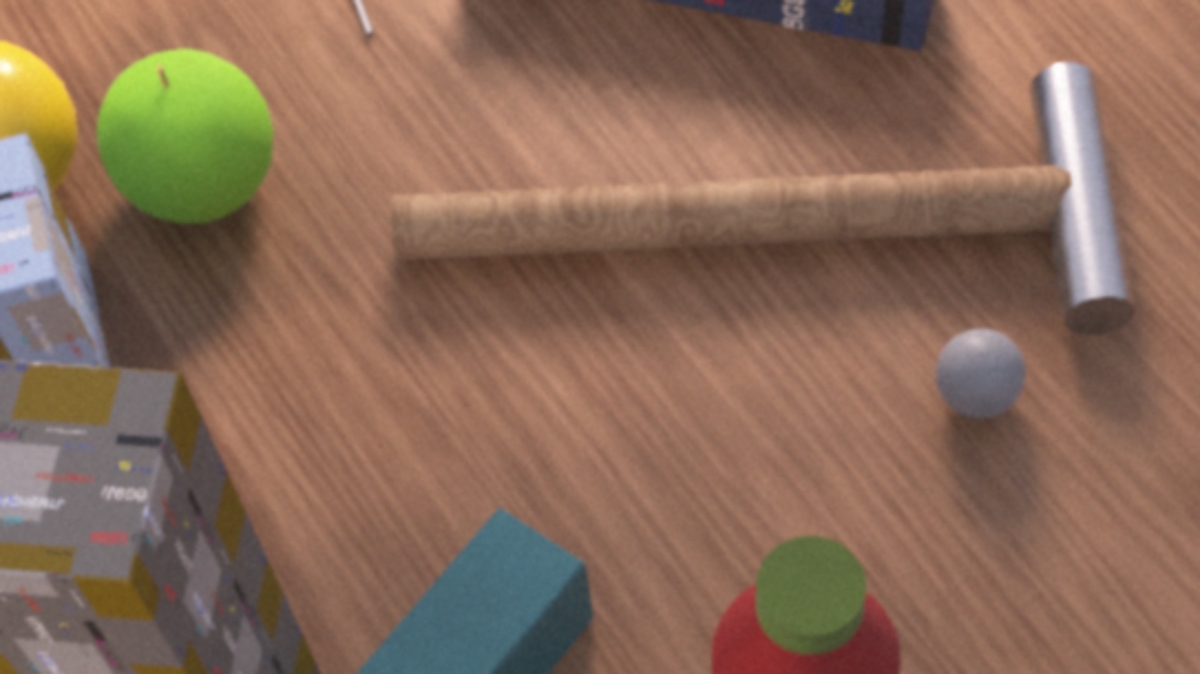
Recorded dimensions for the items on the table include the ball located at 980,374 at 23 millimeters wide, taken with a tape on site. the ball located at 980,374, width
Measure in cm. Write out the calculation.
Physical size ≈ 2.3 cm (given)
There's nothing to calculate: the width is 2.3 cm.
